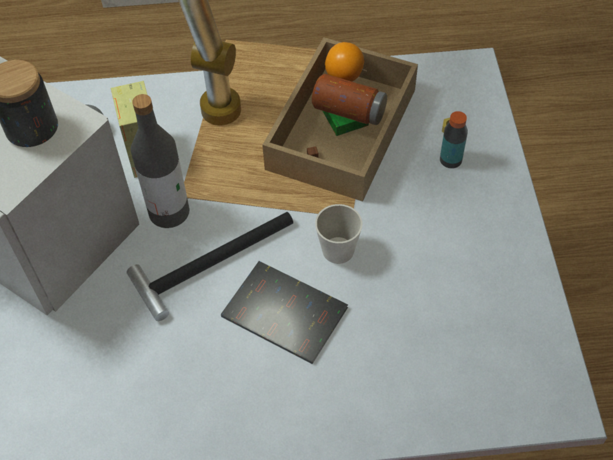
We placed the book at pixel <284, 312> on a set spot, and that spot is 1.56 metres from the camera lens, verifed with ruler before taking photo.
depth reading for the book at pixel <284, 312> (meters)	1.56
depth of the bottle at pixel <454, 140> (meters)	1.67
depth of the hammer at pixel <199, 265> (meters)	1.6
